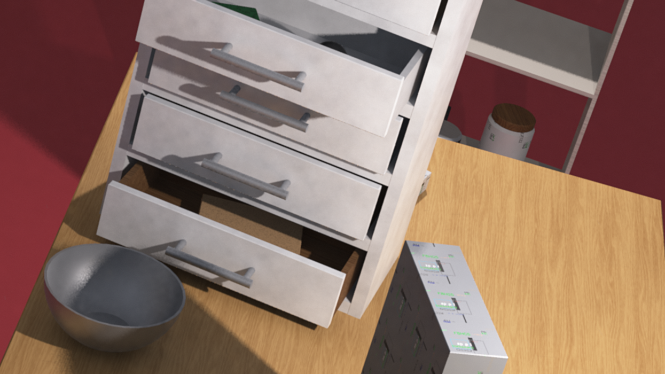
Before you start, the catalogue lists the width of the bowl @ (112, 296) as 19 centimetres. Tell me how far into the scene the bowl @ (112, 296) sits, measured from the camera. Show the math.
Actual size: about 19.0 cm (your figure)
Endpoints: (43, 281), (179, 315)
Apparent size = sqrt((179 - 43)^2 + (315 - 281)^2) = 140 px
Focal length: about 2040 px
Depth = focal length * actual size / apparent size = 2040 * 19.0 / 140 = 276.9 cm
